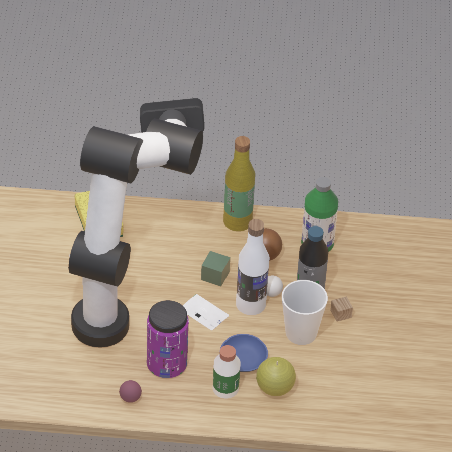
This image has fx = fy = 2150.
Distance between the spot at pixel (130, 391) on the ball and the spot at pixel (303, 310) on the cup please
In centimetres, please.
roughly 40 cm
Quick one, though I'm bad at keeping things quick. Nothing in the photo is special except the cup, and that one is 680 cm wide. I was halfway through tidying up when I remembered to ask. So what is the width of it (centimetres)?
About 8 cm, going by the photo. Is 680 cm a typo?
